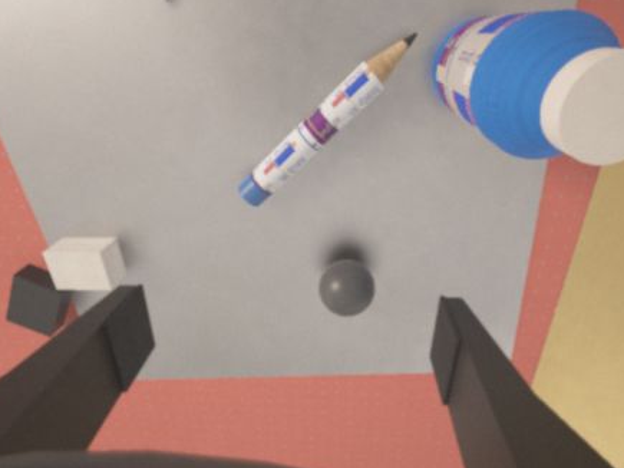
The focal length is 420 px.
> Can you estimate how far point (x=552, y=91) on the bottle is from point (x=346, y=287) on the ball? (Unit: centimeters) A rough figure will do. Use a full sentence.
The direct distance between point (x=346, y=287) on the ball and point (x=552, y=91) on the bottle works out to 17 cm.
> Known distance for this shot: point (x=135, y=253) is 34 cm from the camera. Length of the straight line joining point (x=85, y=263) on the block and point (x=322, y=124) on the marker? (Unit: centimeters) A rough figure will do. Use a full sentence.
The direct distance between point (x=85, y=263) on the block and point (x=322, y=124) on the marker works out to 20 cm.
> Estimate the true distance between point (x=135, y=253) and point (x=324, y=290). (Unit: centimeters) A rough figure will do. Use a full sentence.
The segment joining point (x=135, y=253) and point (x=324, y=290) has a length of 16 cm.
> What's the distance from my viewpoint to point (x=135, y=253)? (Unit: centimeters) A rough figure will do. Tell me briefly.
In camera coordinates, point (x=135, y=253) has a depth of 34 cm.
